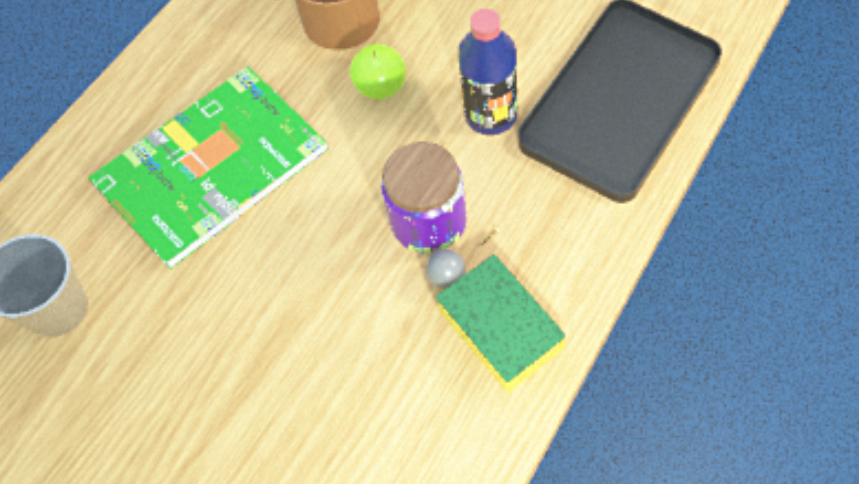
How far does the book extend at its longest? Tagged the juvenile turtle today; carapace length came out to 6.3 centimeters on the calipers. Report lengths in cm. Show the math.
Depth ≈ 112.6 cm
Edges: (128, 223), (287, 103)
Span in the image = √((287 − 128)² + (223 − 103)²) = 199 px
Focal length ≈ 1060 px
Physical span = depth × span in the image / focal length = 112.6 × 199 / 1060 = 21.1 cm
